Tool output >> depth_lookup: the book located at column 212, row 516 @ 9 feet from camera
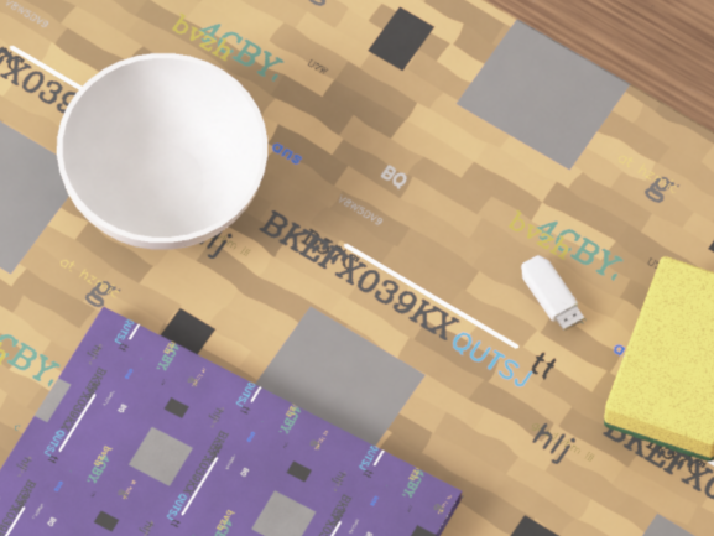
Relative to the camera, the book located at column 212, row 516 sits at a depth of 9 feet.
